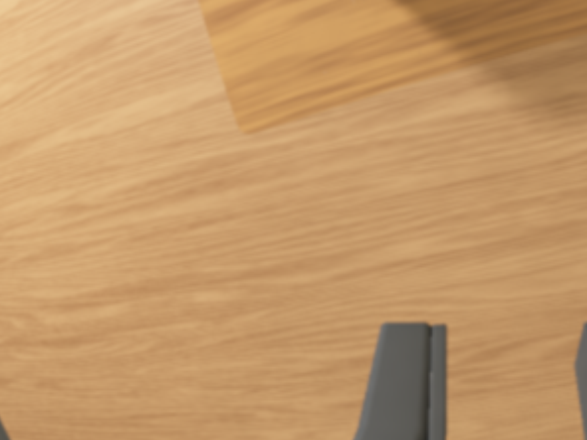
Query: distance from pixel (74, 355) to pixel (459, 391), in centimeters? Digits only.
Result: 35.9
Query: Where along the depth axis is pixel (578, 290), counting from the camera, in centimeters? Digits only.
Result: 38.7
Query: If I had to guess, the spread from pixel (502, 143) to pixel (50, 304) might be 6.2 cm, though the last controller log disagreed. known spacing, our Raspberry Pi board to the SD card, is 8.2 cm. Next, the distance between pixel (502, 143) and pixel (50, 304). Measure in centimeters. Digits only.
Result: 43
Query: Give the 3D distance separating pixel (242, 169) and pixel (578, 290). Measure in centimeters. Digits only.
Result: 24.1
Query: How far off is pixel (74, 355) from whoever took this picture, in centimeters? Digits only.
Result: 59.6
